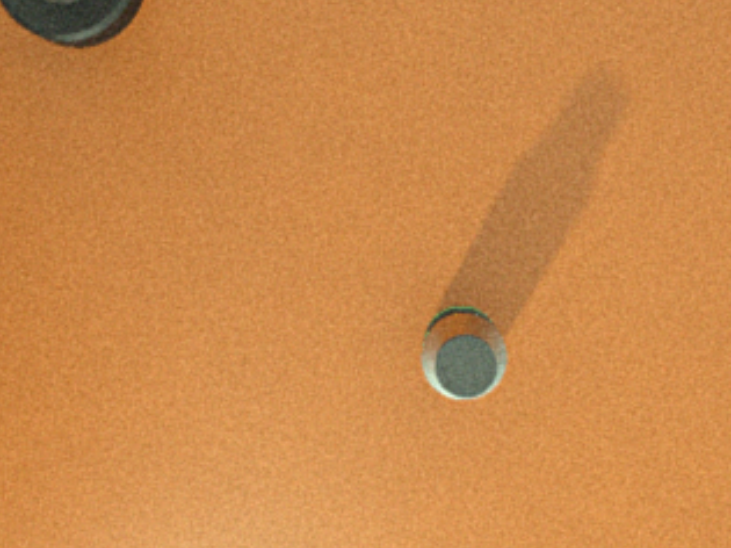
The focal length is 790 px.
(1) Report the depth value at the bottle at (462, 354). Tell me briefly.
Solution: 37.9 centimeters or so.
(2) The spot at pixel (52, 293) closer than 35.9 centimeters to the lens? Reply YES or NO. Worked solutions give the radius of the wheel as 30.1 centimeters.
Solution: NO
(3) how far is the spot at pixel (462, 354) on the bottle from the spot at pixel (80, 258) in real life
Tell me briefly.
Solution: Straight line: 26.6 centimeters.
